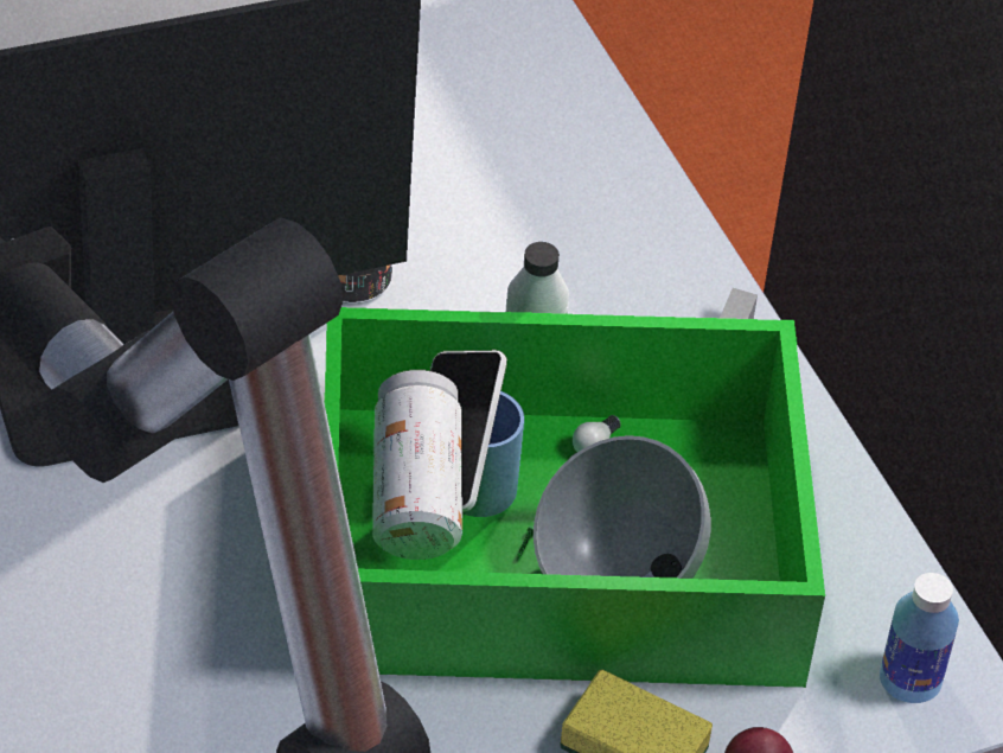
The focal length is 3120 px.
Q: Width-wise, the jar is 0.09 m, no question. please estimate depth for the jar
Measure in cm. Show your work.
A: True size = 9.0 cm (as stated)
Edges: (374, 464), (460, 464)
Size in pixels = 460 - 374 = 86 px
Depth = focal length · true size / size in pixels = 3120 · 9.0 / 86 = 326.5 cm
